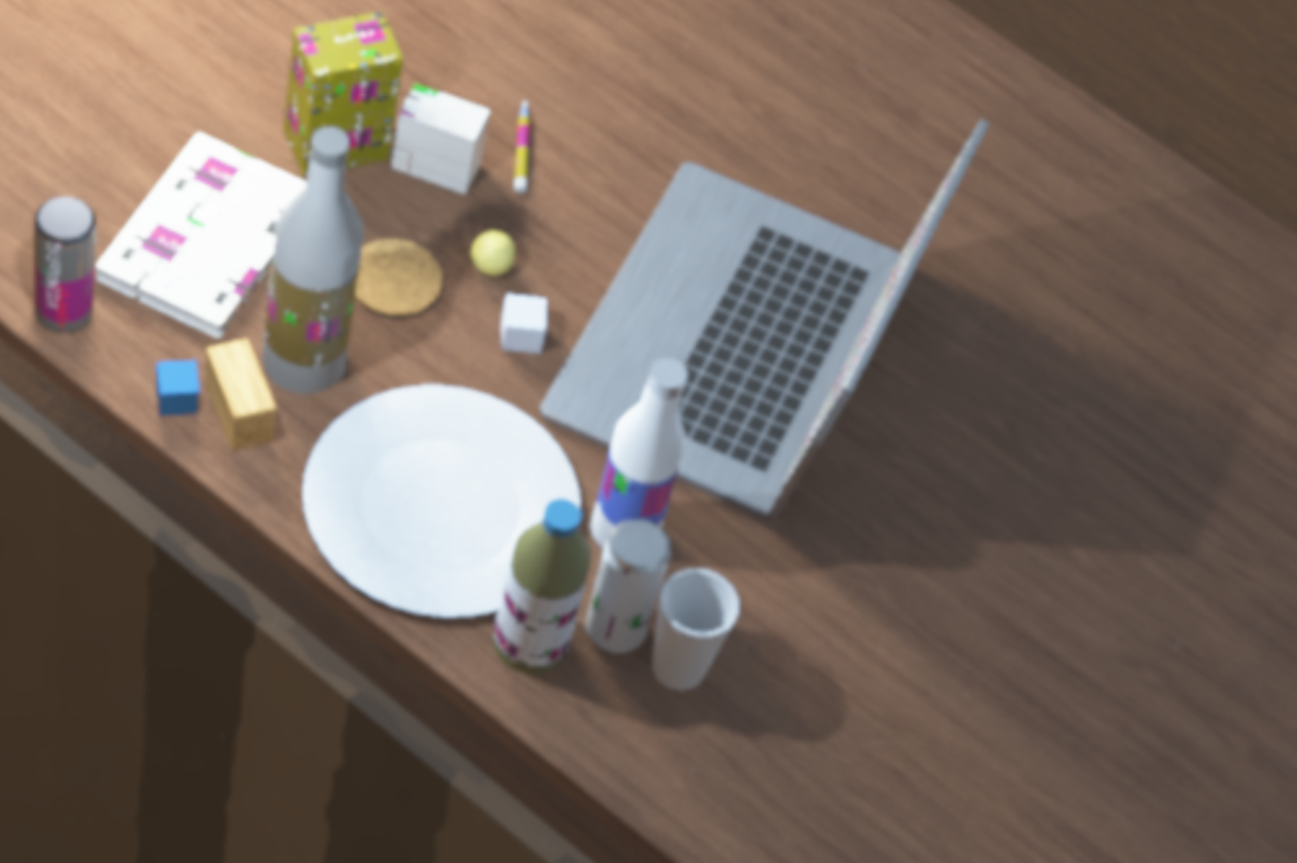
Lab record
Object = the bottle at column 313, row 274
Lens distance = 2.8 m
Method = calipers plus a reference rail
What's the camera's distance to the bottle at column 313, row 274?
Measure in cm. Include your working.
Depth ≈ 280.0 cm (given)
There's nothing to calculate: the depth is 280.0 cm.
